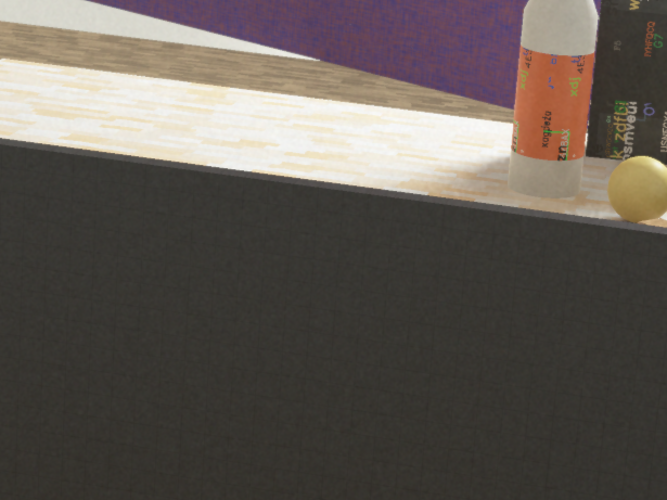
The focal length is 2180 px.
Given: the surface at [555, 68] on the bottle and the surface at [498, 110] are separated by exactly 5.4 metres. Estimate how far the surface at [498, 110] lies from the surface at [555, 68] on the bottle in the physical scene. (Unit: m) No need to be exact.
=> 5.4 metres
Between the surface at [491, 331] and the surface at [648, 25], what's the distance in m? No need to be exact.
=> 0.8 metres
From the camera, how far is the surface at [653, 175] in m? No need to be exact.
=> 2.6 metres
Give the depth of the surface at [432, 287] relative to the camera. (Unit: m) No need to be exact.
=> 2.2 metres
